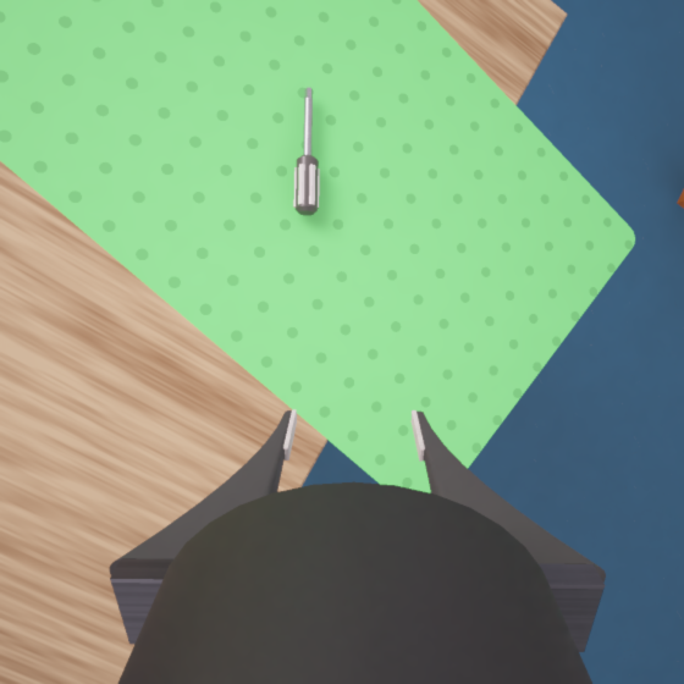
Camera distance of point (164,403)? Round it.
around 39 centimeters
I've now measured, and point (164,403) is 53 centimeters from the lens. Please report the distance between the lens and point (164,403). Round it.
53 centimeters
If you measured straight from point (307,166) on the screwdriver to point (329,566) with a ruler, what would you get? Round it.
around 53 centimeters
